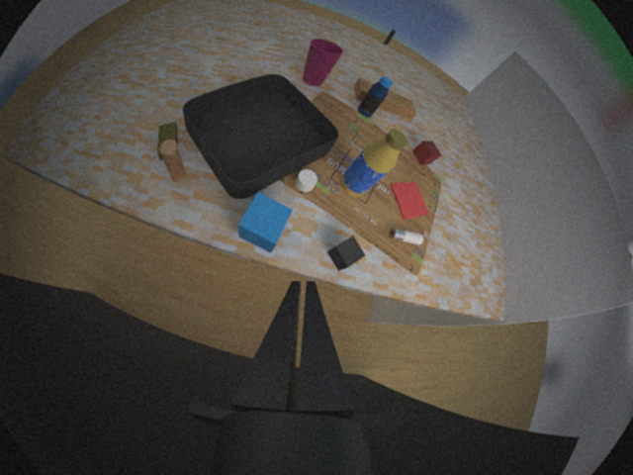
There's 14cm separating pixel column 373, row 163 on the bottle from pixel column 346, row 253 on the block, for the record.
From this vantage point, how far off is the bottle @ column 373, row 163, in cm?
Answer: 31.6
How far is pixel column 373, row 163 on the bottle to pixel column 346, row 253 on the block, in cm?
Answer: 14
